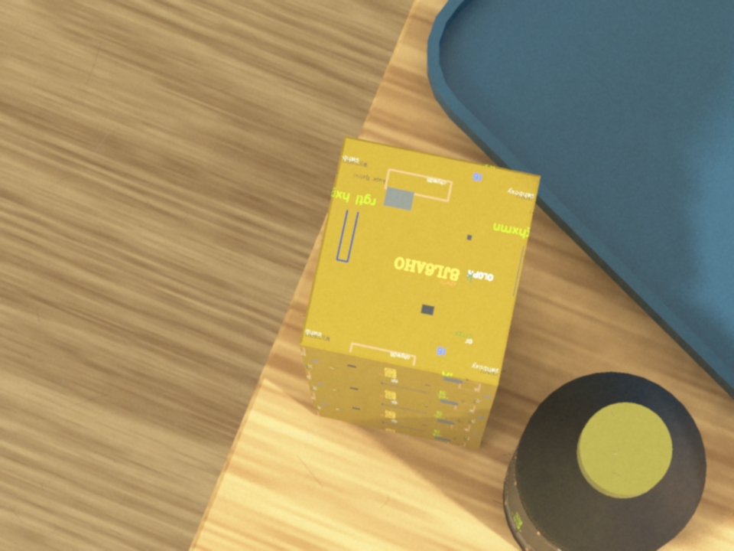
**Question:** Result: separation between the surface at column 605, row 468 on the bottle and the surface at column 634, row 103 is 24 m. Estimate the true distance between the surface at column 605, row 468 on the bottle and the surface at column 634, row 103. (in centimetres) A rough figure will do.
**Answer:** That 24 m doesn't fit this picture. I'd estimate 24 centimetres.

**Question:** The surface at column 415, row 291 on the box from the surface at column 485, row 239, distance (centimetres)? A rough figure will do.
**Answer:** 3 centimetres

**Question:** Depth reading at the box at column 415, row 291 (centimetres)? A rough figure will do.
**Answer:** 86 centimetres

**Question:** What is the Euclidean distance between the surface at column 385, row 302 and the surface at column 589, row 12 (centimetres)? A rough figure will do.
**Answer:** 26 centimetres

